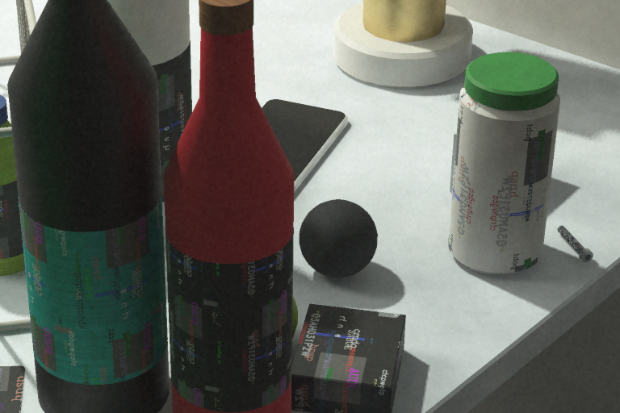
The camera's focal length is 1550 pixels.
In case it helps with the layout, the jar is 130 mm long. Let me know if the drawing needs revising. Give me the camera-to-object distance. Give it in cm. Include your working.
Physical size = 13.0 cm, as given
Edges: (496, 274), (513, 53)
Apparent size = sqrt((513 - 496)^2 + (274 - 53)^2) = 222 px
Distance from the camera = focal length * physical size / apparent size = 1550 * 13.0 / 222 = 90.8 cm
